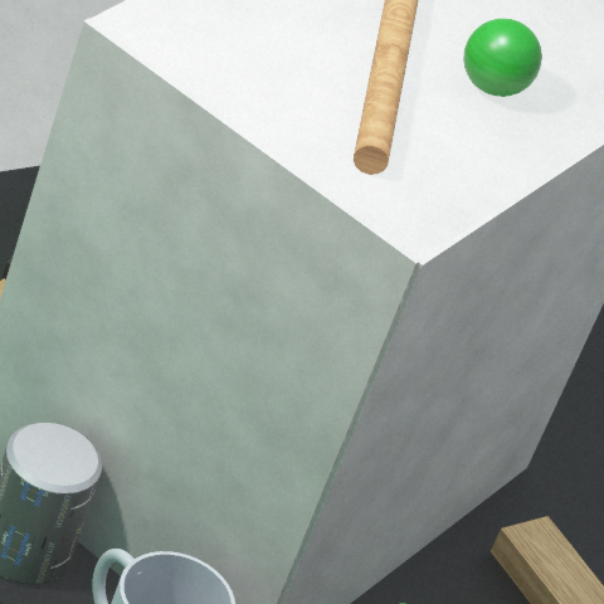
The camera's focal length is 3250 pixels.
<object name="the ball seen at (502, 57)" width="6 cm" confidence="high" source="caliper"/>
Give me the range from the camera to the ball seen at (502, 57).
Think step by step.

Physical span = 6.0 cm (given)
Endpoints: (475, 85), (530, 30)
Span in the image = √((530 - 475)² + (85 - 30)²) = 78 px
Distance from the camera = focal length × physical span / span in the image = 3250 × 6.0 / 78 = 250.0 cm
